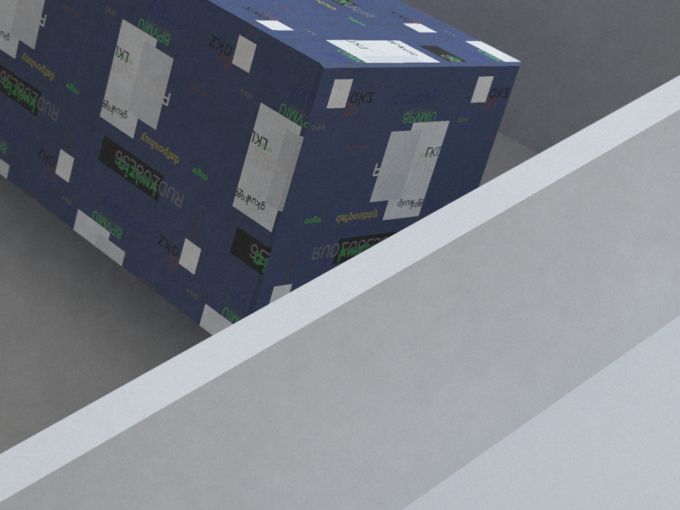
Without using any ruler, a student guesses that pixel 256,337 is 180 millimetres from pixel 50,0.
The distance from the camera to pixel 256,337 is 299 millimetres.
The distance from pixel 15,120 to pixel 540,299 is 153 millimetres.
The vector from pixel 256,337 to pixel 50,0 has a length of 143 millimetres.
